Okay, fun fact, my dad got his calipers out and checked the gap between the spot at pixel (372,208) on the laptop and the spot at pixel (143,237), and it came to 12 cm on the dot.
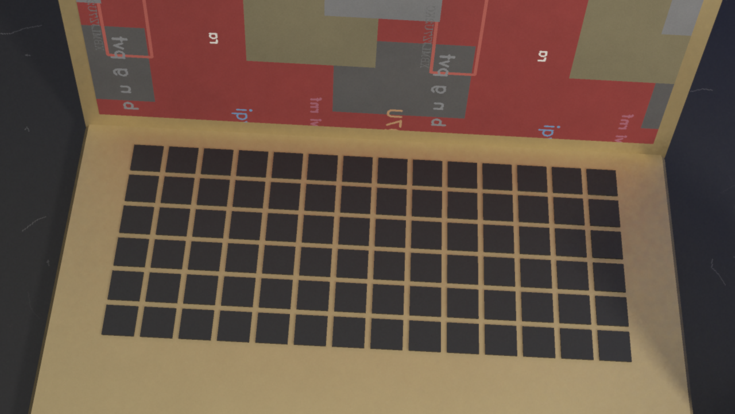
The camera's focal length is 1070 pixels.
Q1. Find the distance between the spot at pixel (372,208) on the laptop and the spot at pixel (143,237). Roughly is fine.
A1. No need to estimate: it's 12 cm.

